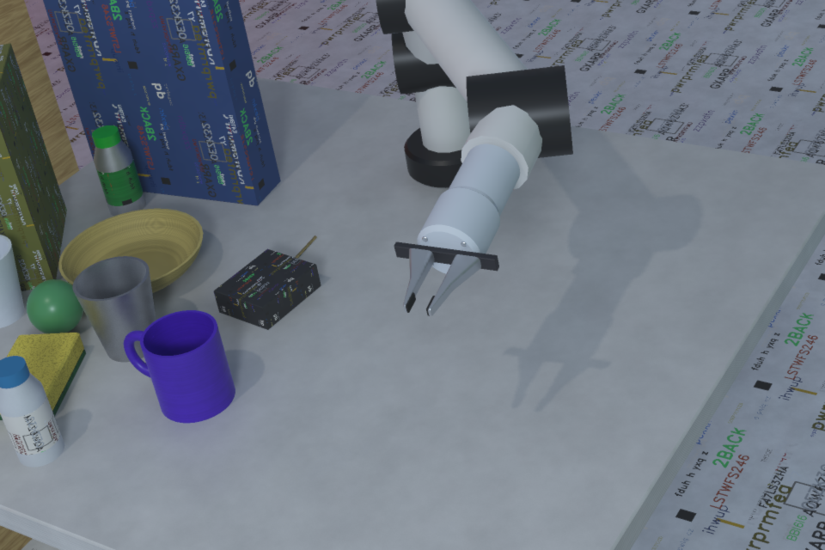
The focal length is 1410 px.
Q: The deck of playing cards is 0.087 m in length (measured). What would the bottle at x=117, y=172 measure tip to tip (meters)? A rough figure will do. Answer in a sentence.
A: It's 0.1 m long.
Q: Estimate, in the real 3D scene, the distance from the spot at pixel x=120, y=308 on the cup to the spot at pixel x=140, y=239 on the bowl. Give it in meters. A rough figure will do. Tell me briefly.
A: Straight line: 0.2 m.
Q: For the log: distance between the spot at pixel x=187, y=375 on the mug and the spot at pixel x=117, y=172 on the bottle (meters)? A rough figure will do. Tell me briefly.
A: About 0.4 m, straight-line.
